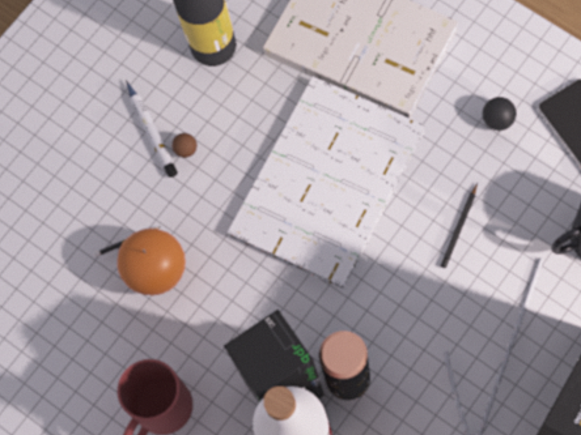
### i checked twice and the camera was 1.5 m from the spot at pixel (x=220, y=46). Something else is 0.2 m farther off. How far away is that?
It works out to 1.7 m.

